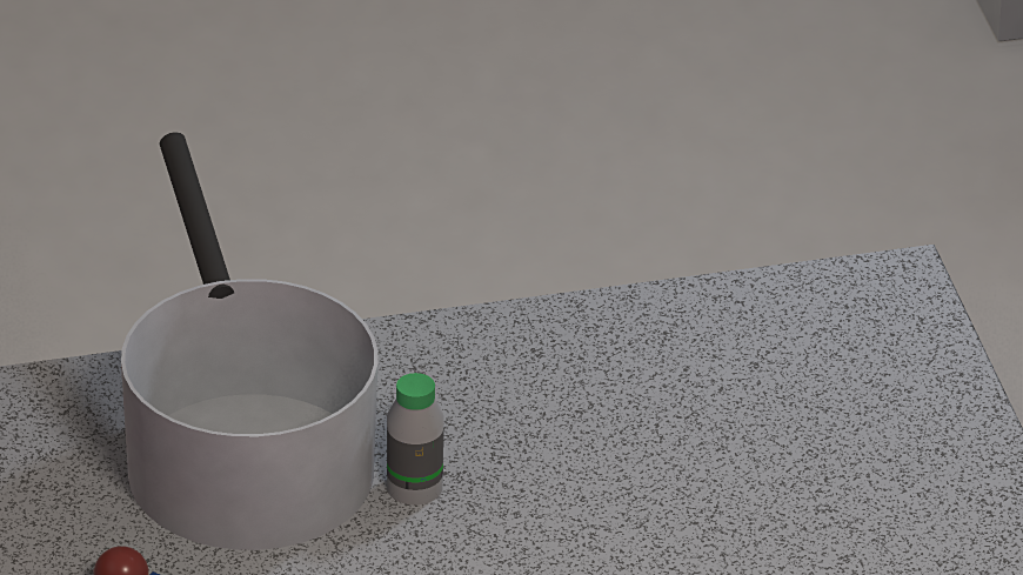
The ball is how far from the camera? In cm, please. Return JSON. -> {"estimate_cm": 471}
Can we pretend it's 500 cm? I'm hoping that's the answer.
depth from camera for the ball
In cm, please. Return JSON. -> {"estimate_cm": 471}
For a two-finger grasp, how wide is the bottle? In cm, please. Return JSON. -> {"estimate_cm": 4}
